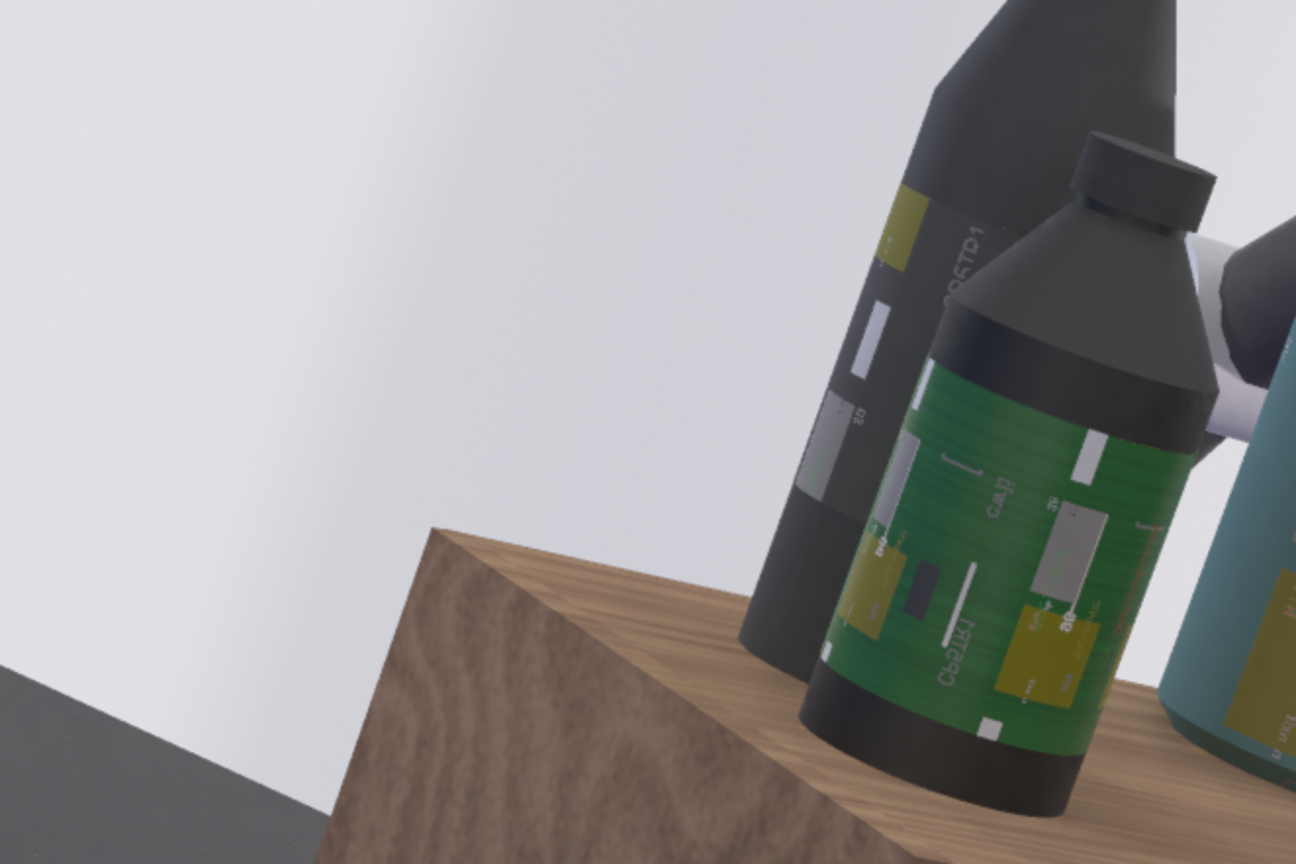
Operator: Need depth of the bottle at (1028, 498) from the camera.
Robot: 1119 millimeters
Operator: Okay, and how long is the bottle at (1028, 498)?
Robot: 147 millimeters
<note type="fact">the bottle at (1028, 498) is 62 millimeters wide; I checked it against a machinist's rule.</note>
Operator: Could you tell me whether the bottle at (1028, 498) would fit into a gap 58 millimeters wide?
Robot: no
